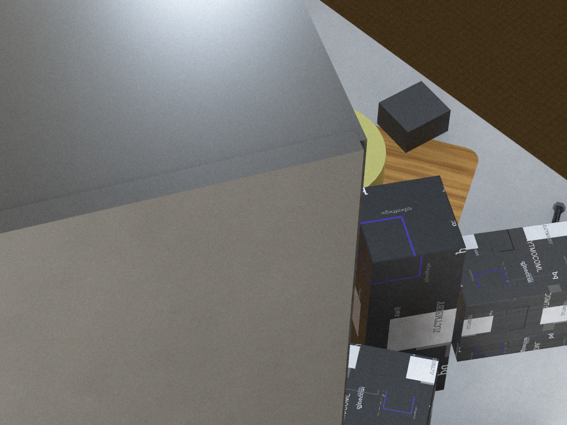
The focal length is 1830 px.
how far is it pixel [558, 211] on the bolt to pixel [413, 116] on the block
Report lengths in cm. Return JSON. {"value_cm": 15.3}
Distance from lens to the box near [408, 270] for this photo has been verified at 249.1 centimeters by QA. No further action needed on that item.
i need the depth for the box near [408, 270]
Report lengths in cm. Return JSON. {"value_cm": 249.1}
